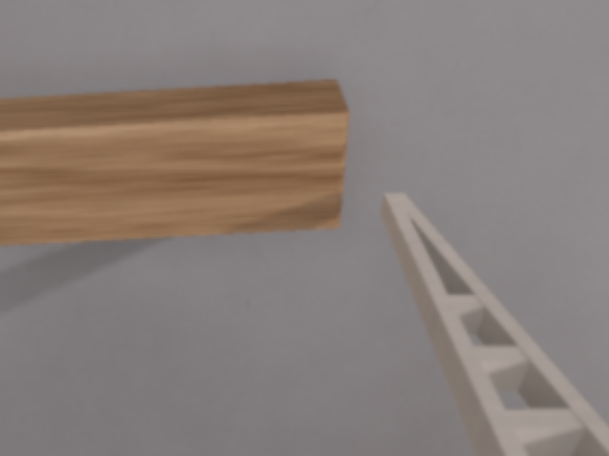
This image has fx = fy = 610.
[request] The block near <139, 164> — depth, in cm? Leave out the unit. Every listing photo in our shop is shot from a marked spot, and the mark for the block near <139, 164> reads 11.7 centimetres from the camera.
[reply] 11.7
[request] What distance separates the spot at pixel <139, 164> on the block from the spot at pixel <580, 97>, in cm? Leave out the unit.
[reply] 9.7
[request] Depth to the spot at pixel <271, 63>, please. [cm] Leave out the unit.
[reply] 12.4
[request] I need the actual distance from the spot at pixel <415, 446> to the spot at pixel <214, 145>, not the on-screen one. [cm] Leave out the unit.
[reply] 15.5
